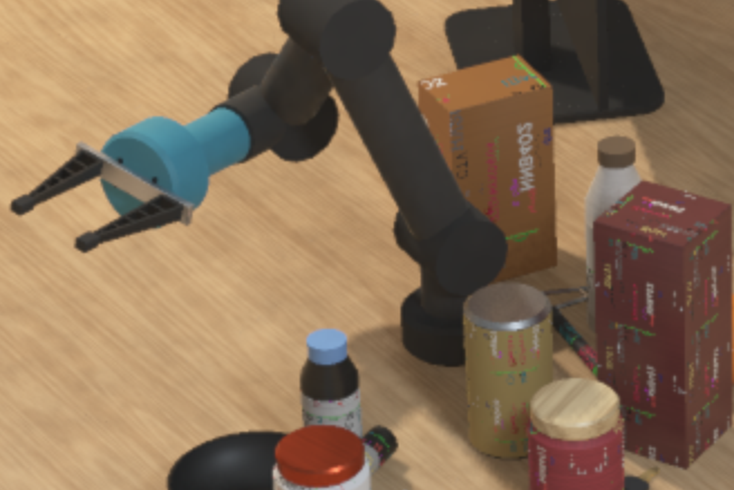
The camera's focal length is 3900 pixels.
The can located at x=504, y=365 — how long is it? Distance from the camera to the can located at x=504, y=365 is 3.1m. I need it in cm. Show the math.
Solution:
Depth ≈ 310.0 cm (your figure)
Edge pixels: (507, 283), (507, 459)
Size in pixels = 459 - 283 = 176 px
True size = depth · size in pixels / focal length = 310.0 · 176 / 3900 = 14.0 cm
